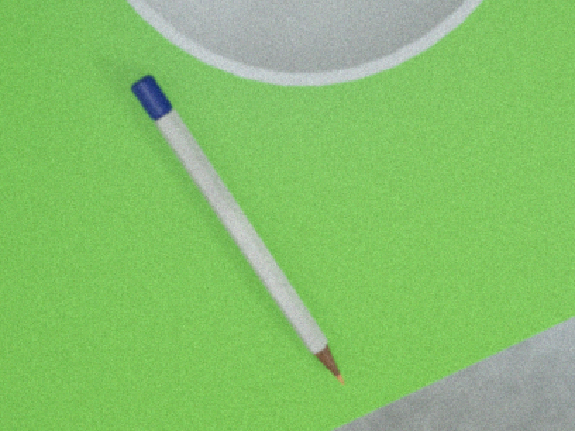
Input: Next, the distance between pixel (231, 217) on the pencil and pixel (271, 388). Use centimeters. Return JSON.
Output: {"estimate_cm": 7}
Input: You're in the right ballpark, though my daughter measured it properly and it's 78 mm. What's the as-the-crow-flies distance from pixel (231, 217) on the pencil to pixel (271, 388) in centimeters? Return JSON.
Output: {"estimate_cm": 7.8}
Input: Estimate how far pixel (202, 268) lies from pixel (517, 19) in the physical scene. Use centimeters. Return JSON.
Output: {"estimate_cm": 13.6}
